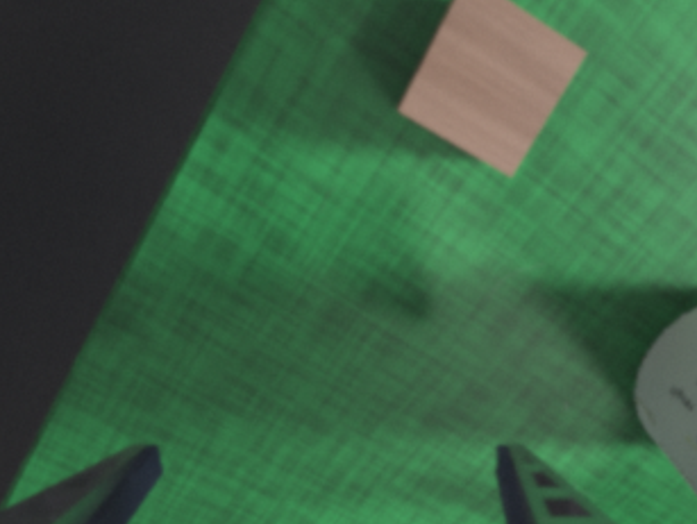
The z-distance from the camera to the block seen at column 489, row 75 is 4.1 in.
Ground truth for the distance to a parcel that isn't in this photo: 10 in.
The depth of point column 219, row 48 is 38.7 in.
